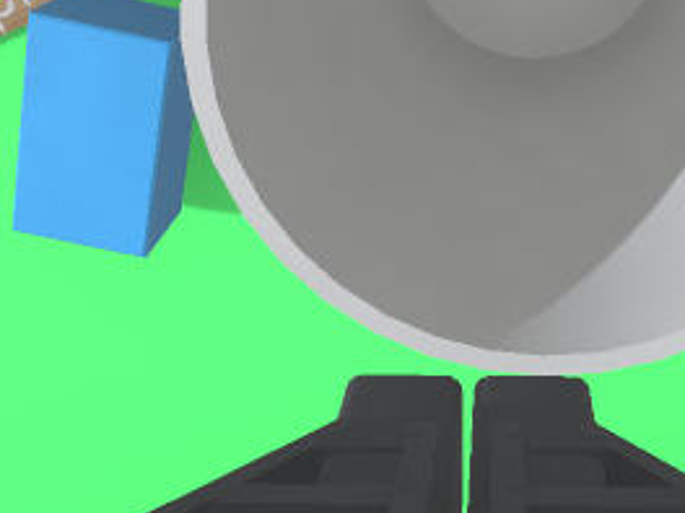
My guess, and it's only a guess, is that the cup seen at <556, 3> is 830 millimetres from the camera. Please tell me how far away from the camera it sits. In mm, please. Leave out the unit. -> 229
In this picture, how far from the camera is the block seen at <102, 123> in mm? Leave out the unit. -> 230
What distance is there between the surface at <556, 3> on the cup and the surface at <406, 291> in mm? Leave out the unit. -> 105
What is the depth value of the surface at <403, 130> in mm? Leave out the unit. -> 185
